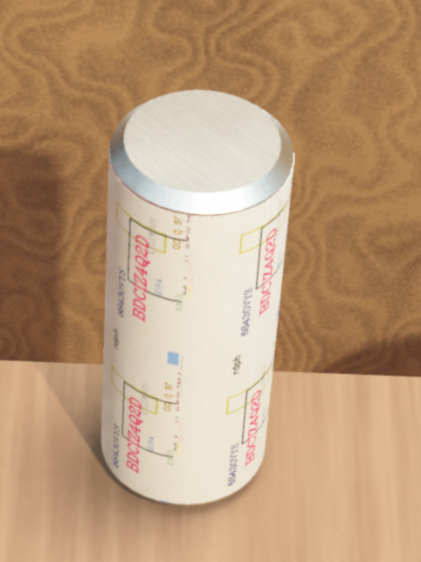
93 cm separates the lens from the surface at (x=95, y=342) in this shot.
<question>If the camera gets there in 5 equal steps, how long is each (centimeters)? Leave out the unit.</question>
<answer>18.6</answer>
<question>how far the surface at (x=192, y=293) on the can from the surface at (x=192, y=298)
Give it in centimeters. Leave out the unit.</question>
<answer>0.2</answer>
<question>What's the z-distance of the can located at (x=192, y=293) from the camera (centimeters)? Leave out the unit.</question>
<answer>66.5</answer>
